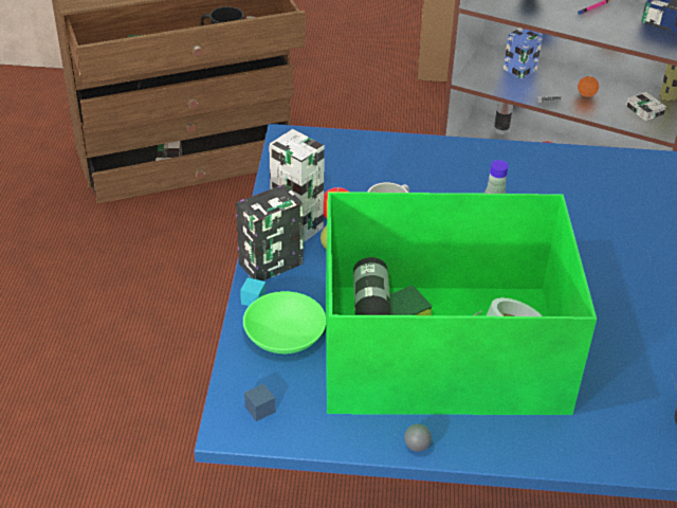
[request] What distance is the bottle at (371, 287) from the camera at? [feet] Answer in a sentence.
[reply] In camera coordinates, the bottle at (371, 287) has a depth of 6.1 feet.
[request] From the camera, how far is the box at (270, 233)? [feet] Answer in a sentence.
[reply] The distance from the camera to the box at (270, 233) is 6.4 feet.
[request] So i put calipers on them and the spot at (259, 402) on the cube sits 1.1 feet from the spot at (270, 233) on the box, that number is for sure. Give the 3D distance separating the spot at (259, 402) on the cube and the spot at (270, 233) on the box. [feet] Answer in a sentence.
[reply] A string stretched from the spot at (259, 402) on the cube to the spot at (270, 233) on the box would measure 1.1 feet.
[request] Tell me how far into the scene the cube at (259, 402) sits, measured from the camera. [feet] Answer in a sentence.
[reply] The range from the camera to the cube at (259, 402) is 5.7 feet.
